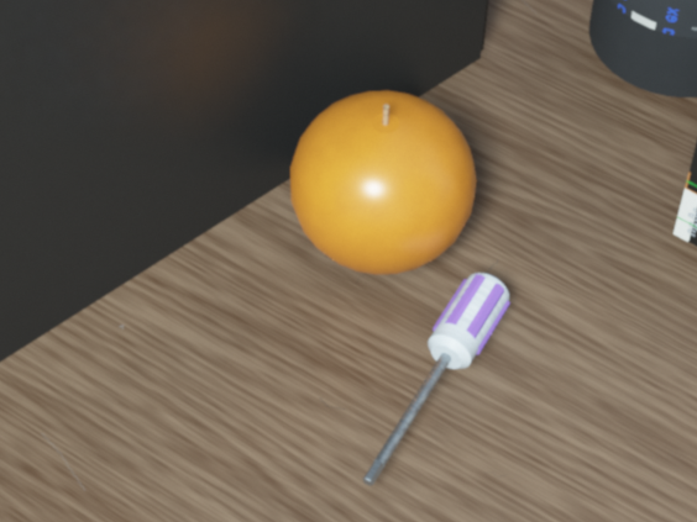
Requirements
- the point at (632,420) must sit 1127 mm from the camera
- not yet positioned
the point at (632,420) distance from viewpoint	731 mm
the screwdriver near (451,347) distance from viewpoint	730 mm
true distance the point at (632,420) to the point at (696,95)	197 mm
